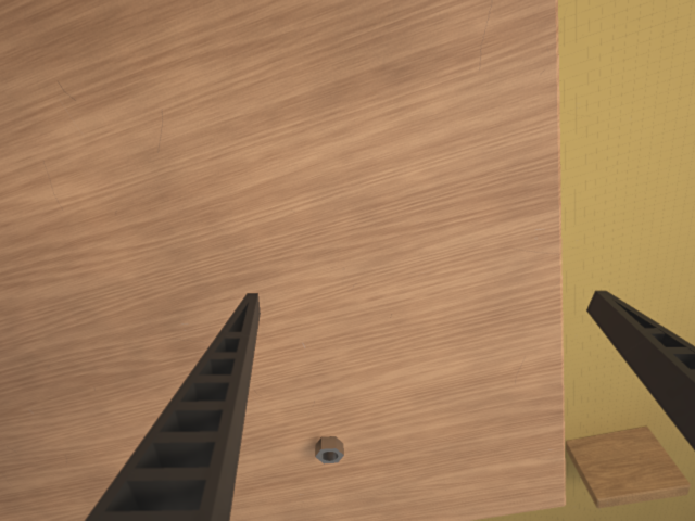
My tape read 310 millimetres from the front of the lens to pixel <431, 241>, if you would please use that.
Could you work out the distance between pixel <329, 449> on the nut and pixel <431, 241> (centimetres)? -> 25.2 cm
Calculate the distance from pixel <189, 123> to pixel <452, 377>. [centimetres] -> 31 cm
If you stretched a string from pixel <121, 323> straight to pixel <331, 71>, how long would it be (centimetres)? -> 26.3 cm
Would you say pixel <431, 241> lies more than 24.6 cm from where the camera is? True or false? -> True
